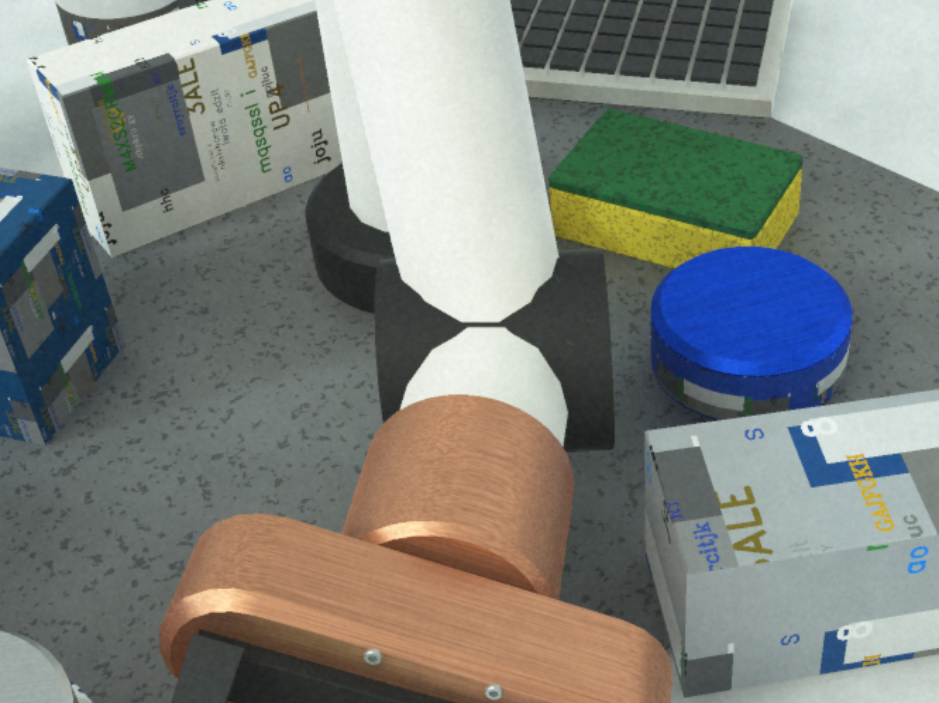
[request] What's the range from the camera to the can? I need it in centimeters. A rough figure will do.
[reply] 62cm
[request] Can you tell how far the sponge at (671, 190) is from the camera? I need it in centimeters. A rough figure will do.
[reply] 69cm
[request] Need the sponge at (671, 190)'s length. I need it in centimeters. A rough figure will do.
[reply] 11cm
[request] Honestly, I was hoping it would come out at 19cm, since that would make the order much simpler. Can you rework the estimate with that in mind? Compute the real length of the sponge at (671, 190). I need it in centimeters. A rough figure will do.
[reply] 11cm
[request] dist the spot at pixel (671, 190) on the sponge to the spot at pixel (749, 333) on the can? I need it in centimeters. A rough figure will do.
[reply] 11cm
